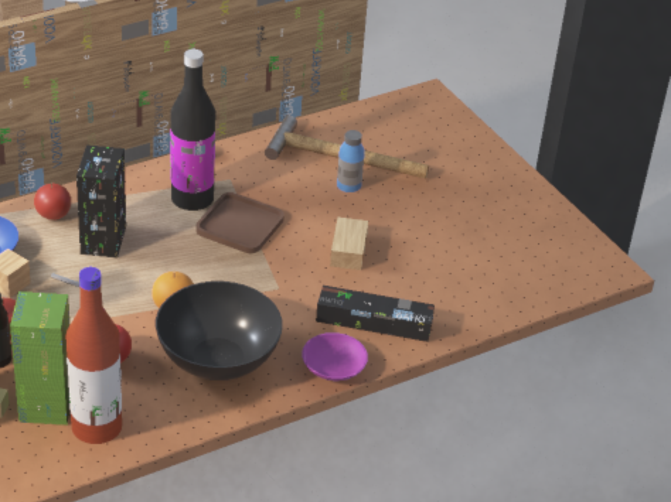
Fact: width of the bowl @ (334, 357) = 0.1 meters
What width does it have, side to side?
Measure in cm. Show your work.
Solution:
Actual size = 10.0 cm, as given
No estimate is needed, so the answer is 10.0 cm.
